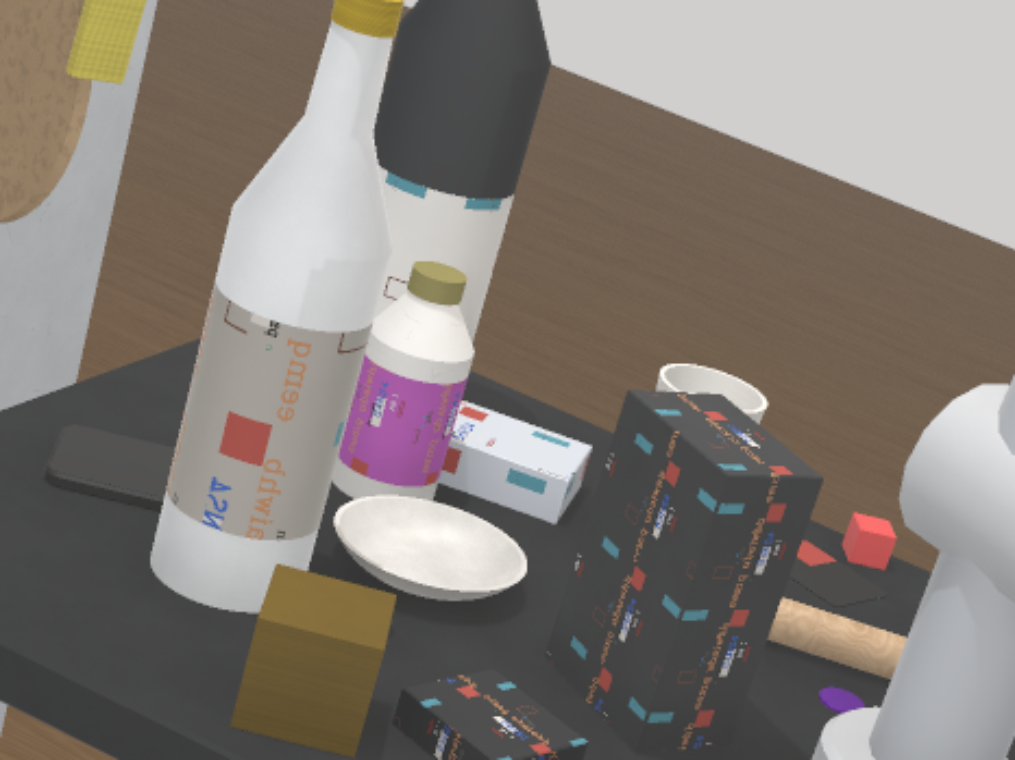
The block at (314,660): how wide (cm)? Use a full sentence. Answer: The true width of the block at (314,660) is 5.6 centimeters.
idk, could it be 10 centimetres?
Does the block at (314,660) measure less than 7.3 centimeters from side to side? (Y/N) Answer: Y.
